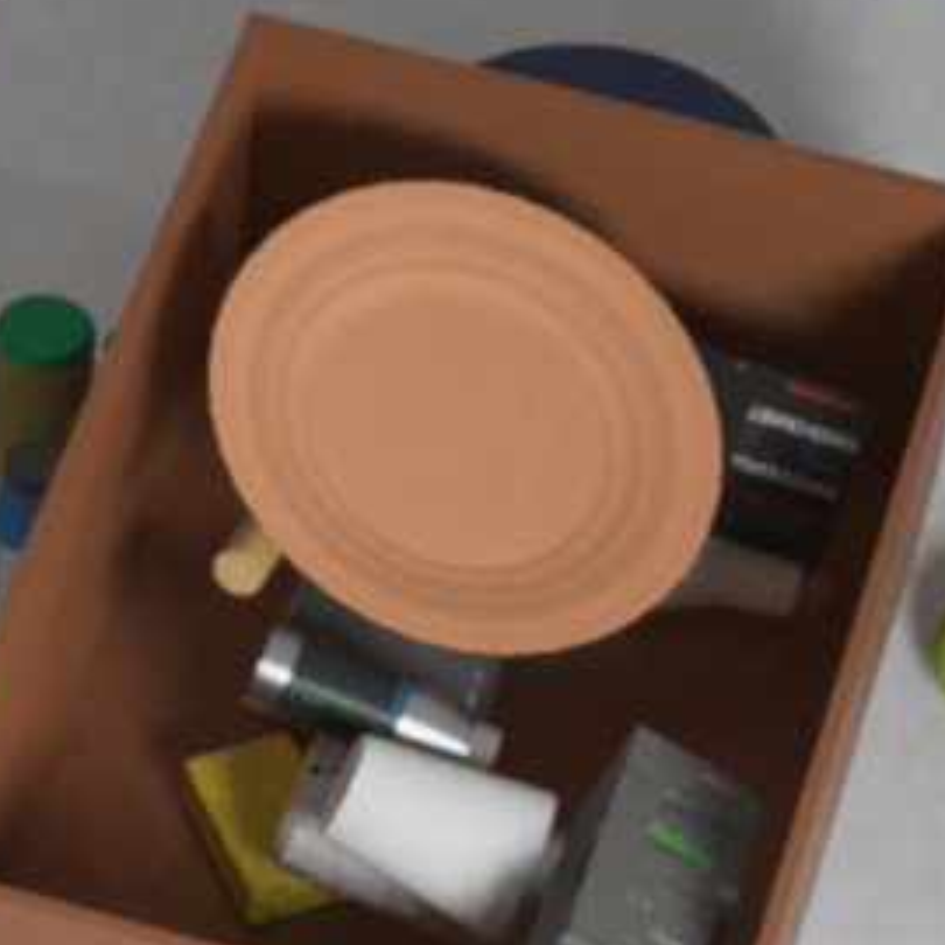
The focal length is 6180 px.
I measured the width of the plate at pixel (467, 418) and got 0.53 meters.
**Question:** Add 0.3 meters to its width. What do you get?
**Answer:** 0.83 meters.

